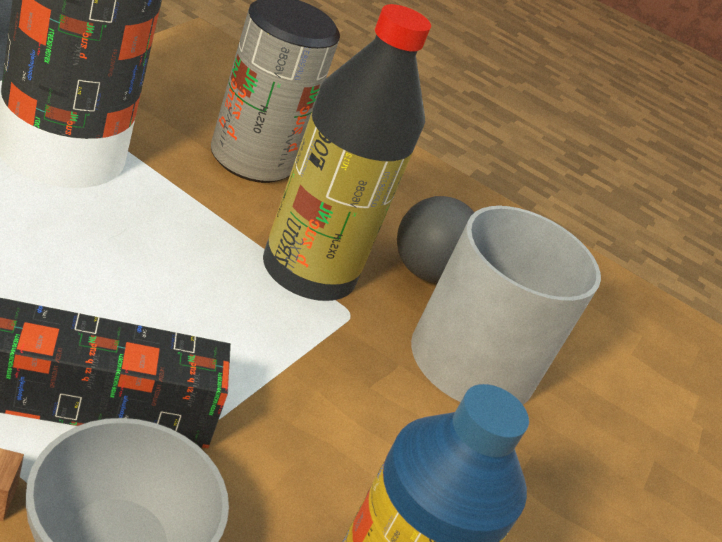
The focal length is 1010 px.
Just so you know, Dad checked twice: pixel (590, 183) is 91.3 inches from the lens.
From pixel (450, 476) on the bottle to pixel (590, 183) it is 79.8 inches.
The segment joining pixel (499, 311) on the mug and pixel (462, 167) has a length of 66.6 inches.
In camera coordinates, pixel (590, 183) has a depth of 91.3 inches.
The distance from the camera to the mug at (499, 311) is 20.2 inches.
